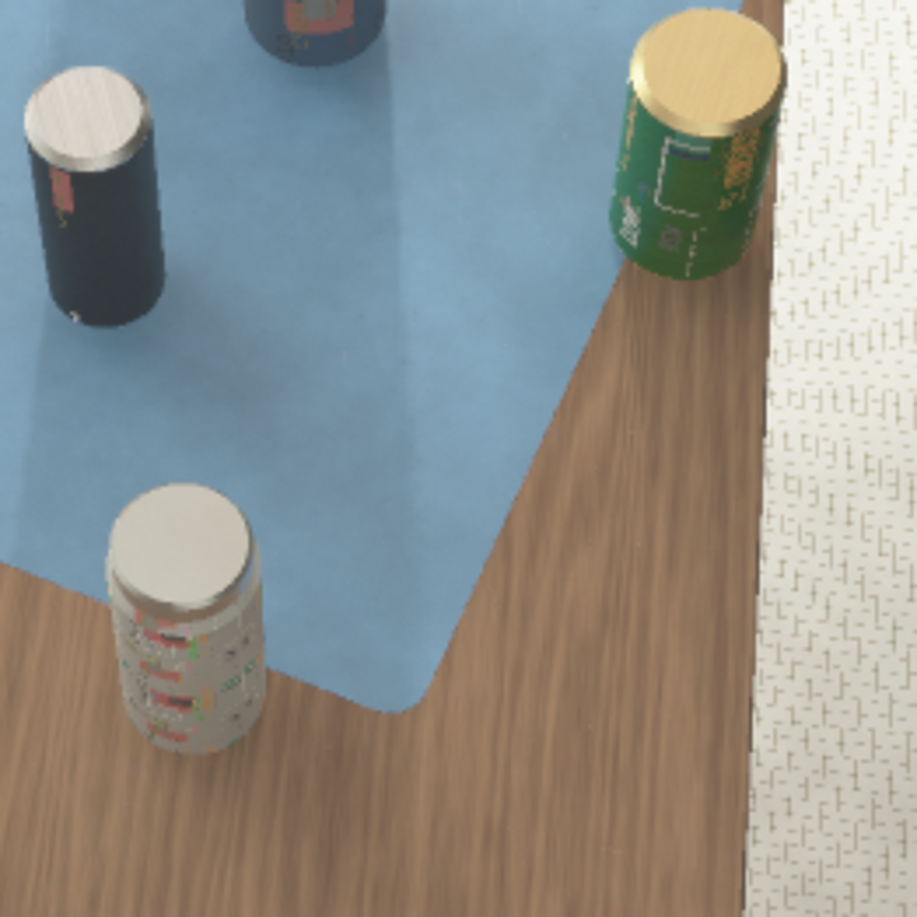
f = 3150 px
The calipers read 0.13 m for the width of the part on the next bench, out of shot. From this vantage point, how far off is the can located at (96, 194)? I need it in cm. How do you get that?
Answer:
Real size ≈ 5.0 cm
Opposite edges: (35, 203), (154, 192)
Size in pixels = √((154 - 35)² + (203 - 192)²) = 120 px
Depth = focal length × real size / size in pixels = 3150 × 5.0 / 120 = 131.2 cm
